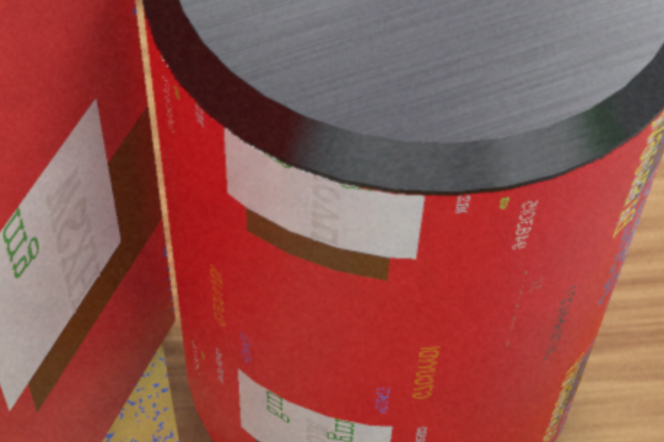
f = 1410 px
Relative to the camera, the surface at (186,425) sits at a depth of 26.3cm.
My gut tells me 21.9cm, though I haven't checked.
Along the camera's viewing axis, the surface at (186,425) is 26.3cm out.
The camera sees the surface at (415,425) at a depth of 21.4cm.
